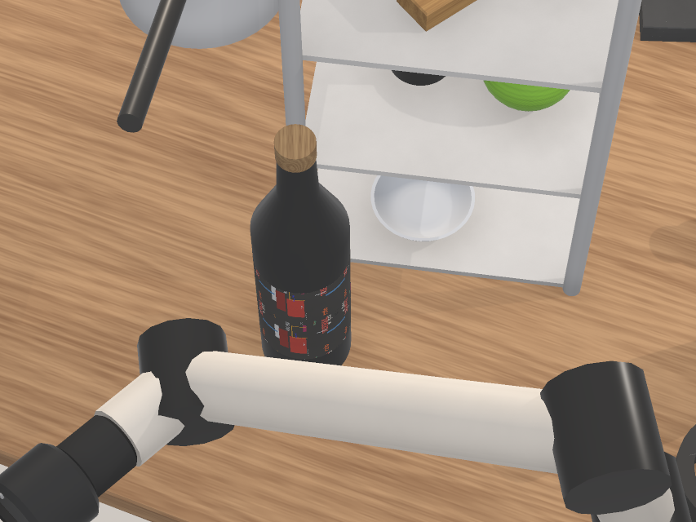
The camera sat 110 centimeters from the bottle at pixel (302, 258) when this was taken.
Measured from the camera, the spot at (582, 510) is 93 centimeters away.
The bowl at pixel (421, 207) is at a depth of 129.6 centimeters.
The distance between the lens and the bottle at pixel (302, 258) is 110 centimeters.
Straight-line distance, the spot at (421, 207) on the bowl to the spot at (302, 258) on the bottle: 21.5 centimeters.
